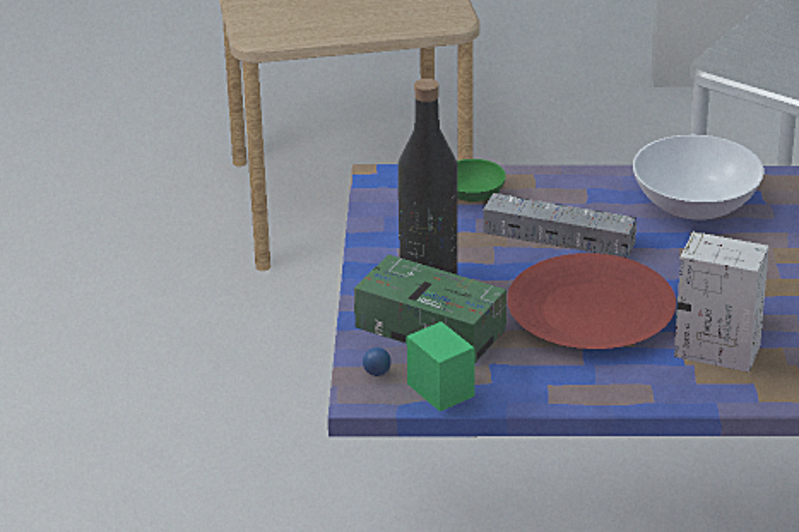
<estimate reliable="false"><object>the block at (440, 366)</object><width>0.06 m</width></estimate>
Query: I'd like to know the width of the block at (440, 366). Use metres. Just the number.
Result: 0.08
